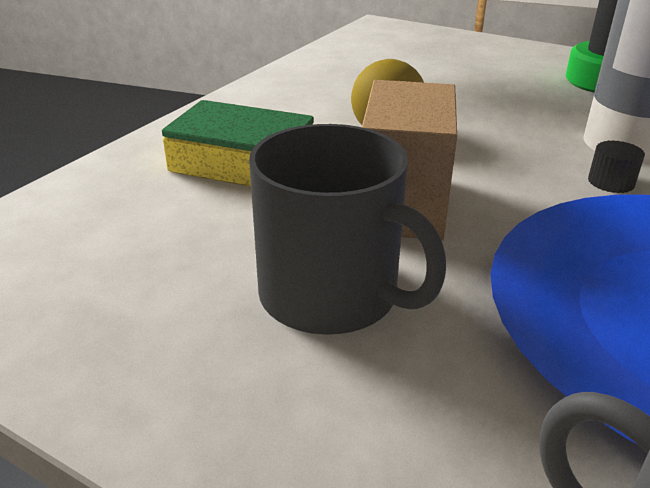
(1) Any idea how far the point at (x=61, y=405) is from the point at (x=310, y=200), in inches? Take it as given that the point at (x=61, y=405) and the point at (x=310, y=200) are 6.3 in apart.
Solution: 6.3 in
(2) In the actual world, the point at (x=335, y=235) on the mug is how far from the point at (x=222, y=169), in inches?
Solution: 8 in
